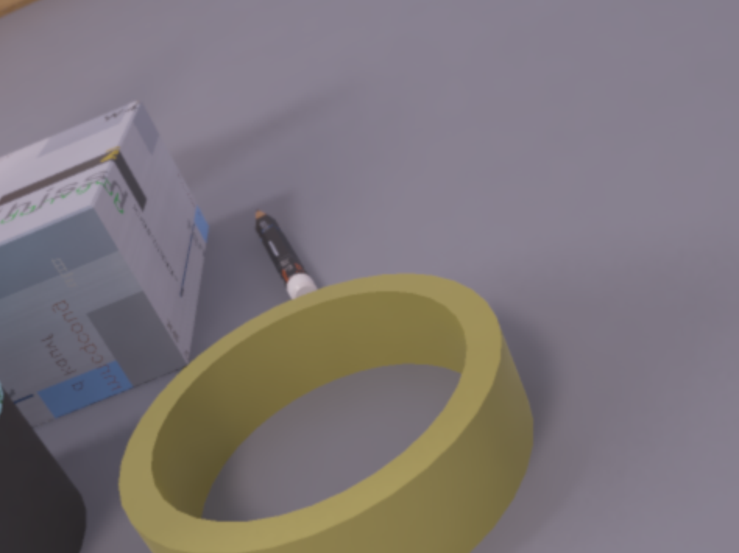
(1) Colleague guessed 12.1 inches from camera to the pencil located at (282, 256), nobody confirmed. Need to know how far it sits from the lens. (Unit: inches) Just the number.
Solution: 12.3
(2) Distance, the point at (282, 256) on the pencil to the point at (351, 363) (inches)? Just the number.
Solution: 3
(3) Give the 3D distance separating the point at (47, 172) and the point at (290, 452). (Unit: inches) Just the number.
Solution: 5.8
